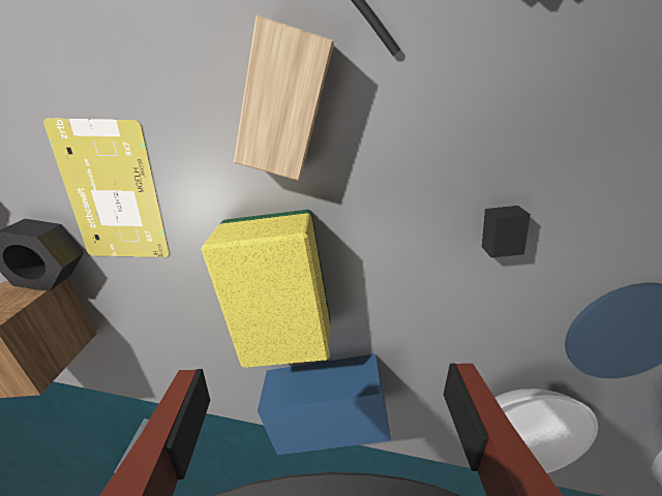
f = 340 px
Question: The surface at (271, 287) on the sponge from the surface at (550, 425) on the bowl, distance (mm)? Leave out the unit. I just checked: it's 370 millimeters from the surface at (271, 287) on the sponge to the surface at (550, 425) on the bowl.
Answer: 370

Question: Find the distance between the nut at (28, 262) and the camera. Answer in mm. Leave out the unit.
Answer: 300

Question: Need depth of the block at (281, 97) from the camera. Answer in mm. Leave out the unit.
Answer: 215

